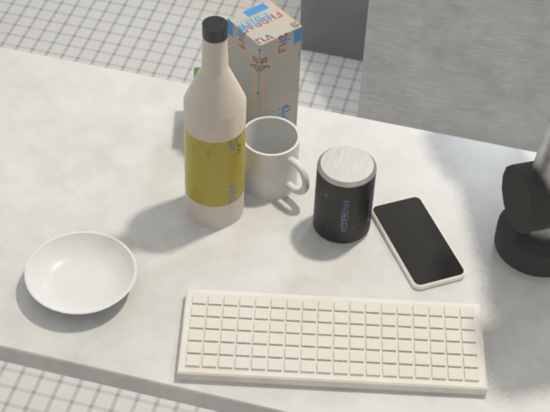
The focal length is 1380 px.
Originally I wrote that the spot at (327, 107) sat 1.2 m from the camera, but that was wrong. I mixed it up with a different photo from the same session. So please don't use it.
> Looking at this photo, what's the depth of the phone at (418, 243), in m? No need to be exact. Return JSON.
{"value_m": 1.8}
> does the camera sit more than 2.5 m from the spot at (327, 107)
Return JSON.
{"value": true}
